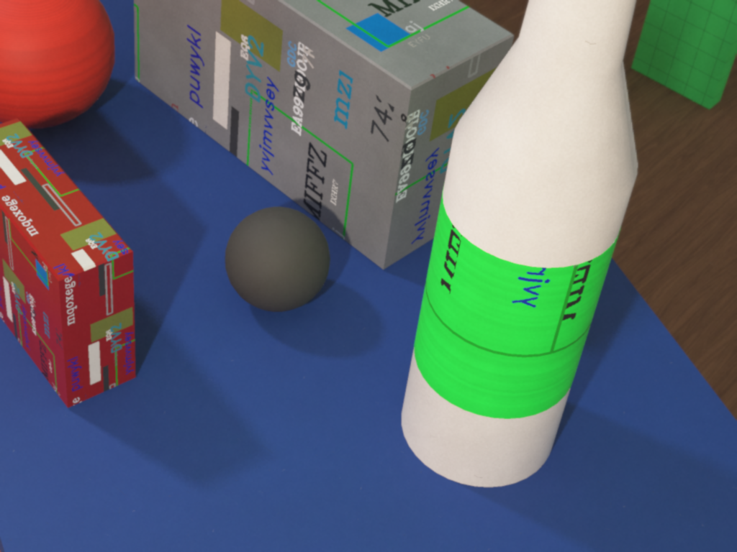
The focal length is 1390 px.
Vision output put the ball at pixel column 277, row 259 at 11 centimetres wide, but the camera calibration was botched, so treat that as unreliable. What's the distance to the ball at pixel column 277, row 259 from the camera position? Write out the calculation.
True span ~ 4.2 cm
Edges: (225, 259), (329, 259)
Span in pixels = 329 - 225 = 104 px
Depth = focal length * true span / span in pixels = 1390 * 4.2 / 104 = 56.1 cm
